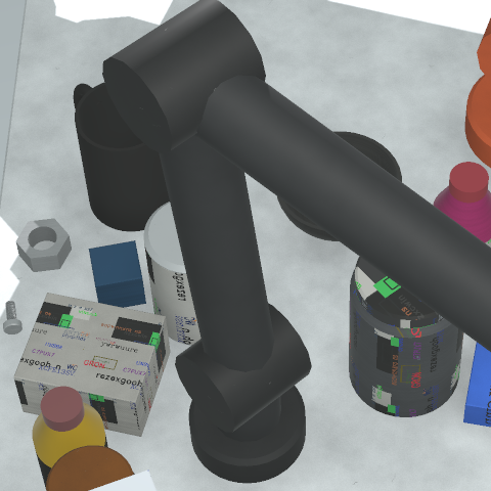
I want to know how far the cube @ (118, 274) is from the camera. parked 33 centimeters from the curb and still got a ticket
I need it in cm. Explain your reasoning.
Physical size ≈ 3.8 cm
Edge pixels: (94, 280), (140, 272)
Size in pixels = √((140 - 94)² + (280 - 272)²) = 47 px
Focal length ≈ 1810 px
Depth = focal length · physical size / size in pixels = 1810 · 3.8 / 47 = 146.3 cm
